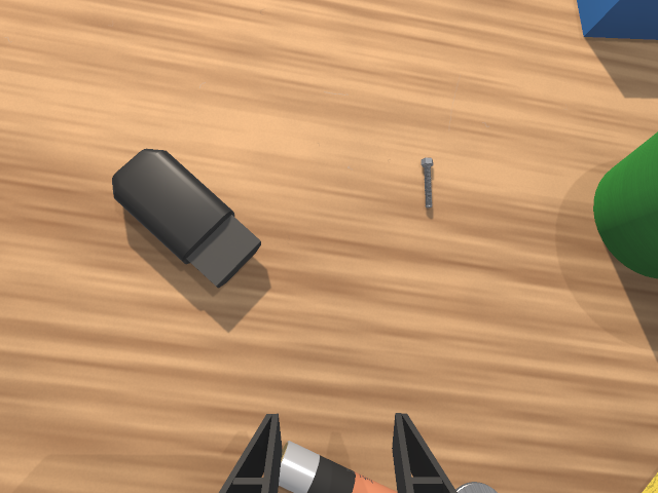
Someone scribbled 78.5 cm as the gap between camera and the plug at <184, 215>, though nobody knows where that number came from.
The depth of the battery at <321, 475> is 15.1 cm.
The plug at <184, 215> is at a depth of 16.4 cm.
